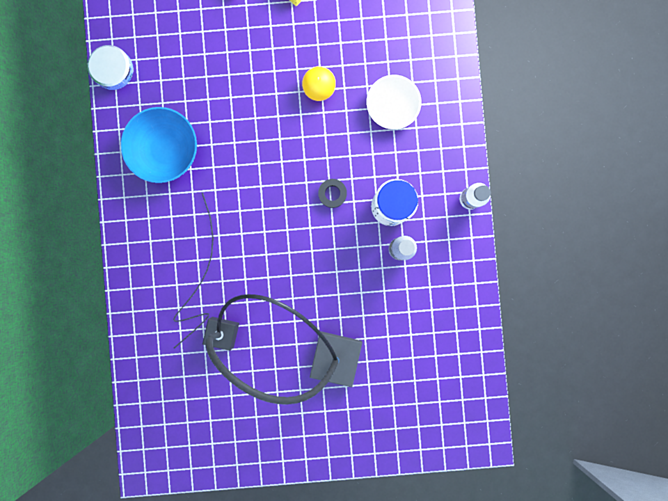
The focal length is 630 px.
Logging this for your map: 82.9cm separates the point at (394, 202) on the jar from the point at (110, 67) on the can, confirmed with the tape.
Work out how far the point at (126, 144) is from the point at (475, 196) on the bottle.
About 90.5cm
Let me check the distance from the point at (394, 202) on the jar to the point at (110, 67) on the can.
82.9cm
